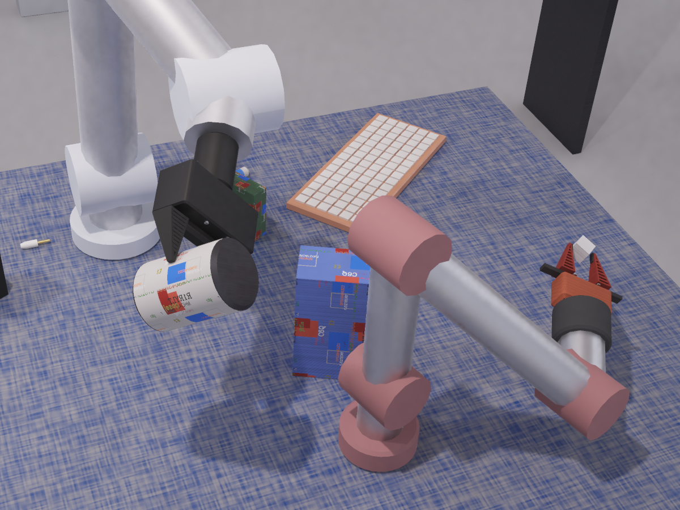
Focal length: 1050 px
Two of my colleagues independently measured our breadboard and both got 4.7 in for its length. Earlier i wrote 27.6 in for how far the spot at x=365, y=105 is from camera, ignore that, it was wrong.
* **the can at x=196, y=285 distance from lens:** 40 in
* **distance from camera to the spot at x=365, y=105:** 142.4 in
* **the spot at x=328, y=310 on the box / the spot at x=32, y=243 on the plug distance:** 19.3 in
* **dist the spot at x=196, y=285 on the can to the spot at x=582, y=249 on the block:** 21.6 in
